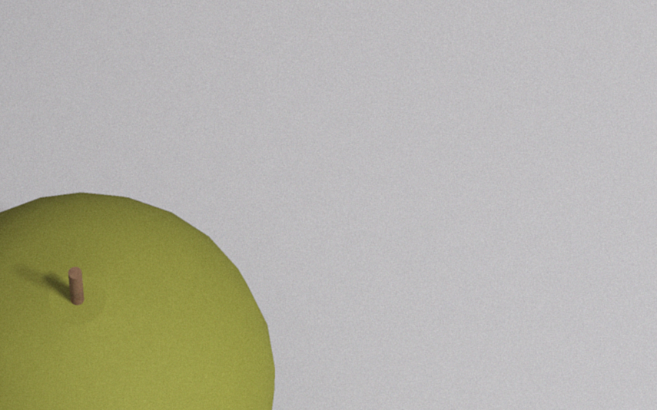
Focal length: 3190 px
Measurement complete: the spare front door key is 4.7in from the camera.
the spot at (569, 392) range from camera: 26in
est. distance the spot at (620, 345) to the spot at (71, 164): 5in
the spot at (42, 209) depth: 24in
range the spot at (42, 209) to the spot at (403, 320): 4in
